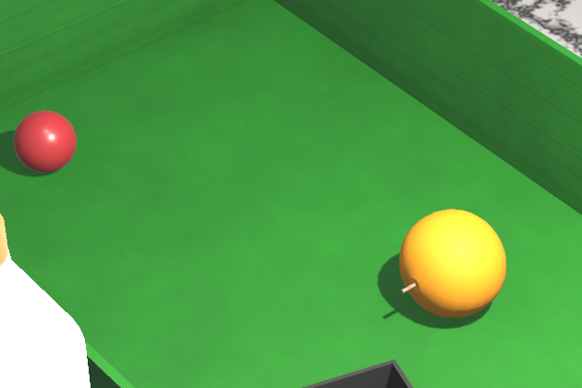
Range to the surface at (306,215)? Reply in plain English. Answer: Depth: 140 cm.
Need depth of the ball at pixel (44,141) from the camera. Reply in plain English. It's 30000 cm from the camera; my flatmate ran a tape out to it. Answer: Roughly 142 cm. The 30000 cm figure must have the wrong number or unit.
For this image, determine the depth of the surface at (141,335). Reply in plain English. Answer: Somewhere near 131 cm.
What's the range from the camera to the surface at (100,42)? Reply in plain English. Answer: Roughly 153 cm.
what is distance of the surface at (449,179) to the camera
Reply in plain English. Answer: Its depth is about 143 cm.
